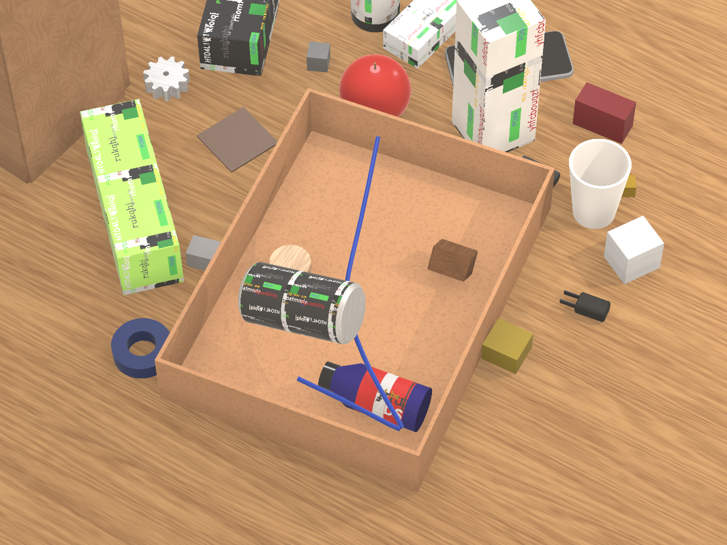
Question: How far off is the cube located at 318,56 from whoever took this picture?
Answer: around 2.68m

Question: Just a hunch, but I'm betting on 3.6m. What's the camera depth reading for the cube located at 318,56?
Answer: around 2.68m

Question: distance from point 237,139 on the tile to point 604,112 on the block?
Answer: around 0.43m

